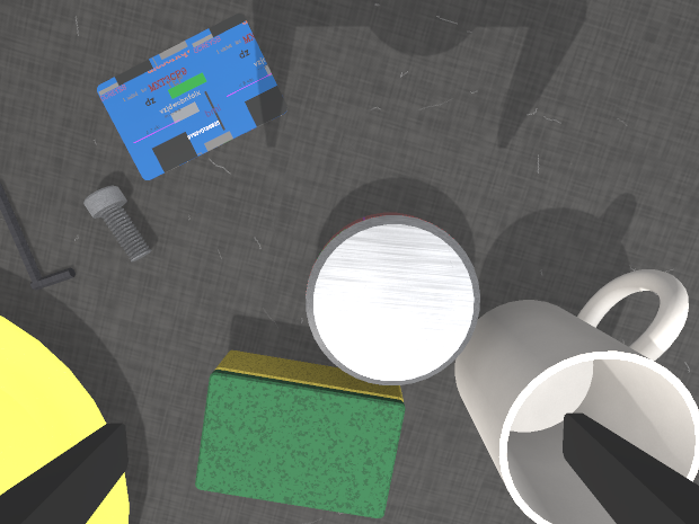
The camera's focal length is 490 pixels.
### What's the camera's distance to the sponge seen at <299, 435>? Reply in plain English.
Around 242 mm.

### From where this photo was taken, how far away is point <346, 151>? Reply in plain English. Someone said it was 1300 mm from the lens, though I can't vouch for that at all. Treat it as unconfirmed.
Roughly 257 mm.

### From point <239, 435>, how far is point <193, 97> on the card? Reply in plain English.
About 174 mm apart.

